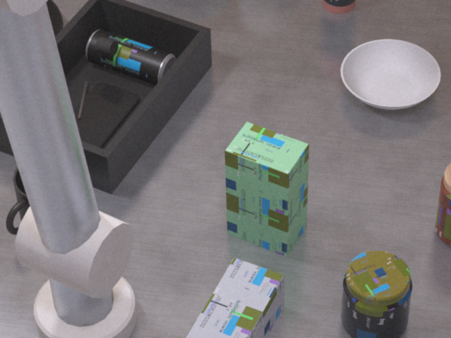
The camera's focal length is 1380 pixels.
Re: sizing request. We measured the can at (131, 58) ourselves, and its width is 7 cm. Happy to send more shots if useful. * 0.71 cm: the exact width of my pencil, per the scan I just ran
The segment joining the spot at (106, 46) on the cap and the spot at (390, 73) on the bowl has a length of 58 cm.
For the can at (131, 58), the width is 7 cm.
